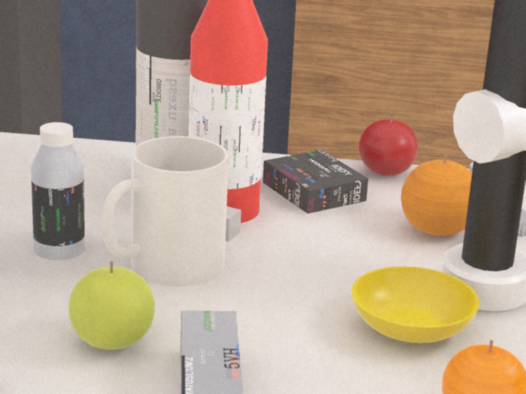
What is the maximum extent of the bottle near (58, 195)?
My estimate is 13.1 cm.
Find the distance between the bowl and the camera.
It's 110.1 cm away.
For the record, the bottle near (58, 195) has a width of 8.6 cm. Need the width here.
8.6 cm wide.
